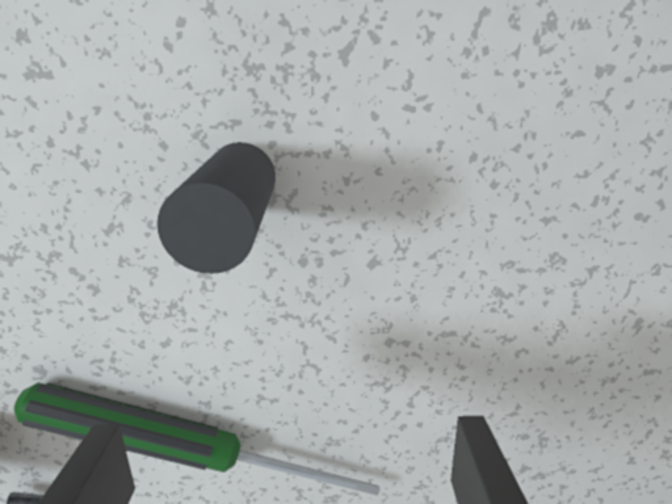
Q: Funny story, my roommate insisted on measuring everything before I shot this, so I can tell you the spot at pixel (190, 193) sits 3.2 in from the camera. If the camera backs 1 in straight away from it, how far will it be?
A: 4.2 in
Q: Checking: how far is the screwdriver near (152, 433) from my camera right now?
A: about 5.6 in
